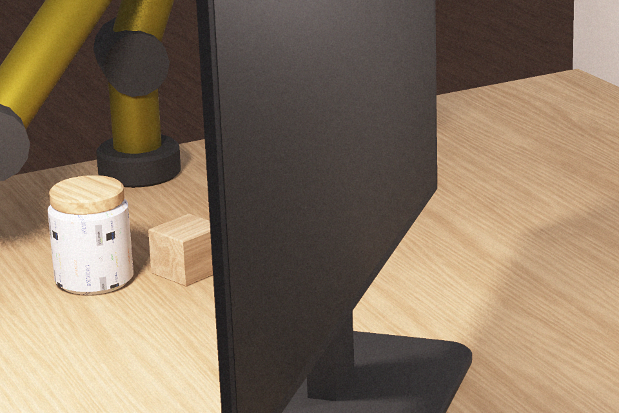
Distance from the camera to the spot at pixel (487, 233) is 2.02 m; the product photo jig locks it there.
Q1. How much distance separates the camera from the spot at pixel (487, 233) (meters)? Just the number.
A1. 2.02

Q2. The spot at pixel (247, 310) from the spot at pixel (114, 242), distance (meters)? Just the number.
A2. 0.56

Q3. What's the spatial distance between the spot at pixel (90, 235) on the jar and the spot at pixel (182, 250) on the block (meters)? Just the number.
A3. 0.1

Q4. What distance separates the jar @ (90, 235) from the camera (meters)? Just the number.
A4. 1.87

